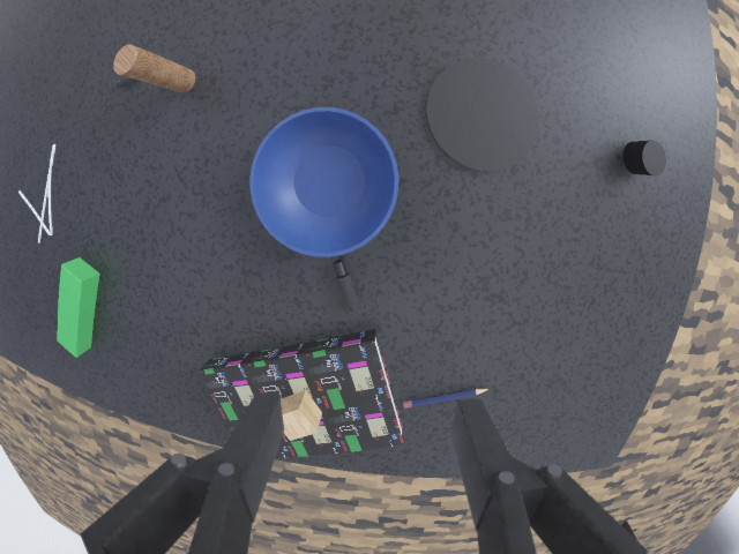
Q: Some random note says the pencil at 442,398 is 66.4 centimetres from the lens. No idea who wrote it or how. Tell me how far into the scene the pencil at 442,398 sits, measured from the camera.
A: The scene depth at the pencil at 442,398 is 32.8 centimetres.
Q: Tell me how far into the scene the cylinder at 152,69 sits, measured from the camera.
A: The scene depth at the cylinder at 152,69 is 19.5 centimetres.
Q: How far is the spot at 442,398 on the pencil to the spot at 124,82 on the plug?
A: A string stretched from the spot at 442,398 on the pencil to the spot at 124,82 on the plug would measure 46.1 centimetres.
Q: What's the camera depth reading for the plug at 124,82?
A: The depth of the plug at 124,82 is 24.8 centimetres.
